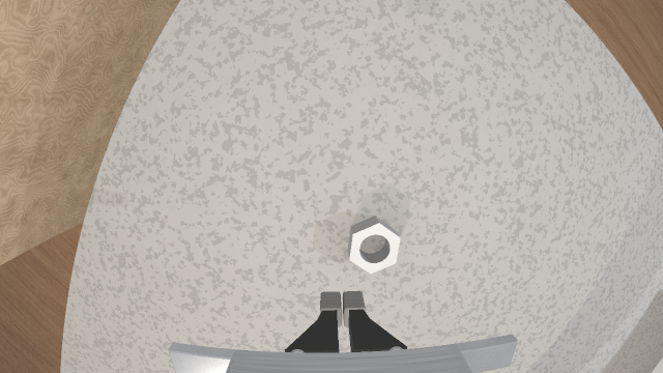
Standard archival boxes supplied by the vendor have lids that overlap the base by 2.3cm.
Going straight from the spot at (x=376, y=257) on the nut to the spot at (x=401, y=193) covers 5.7cm.
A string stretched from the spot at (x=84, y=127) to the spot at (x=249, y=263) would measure 53.3cm.
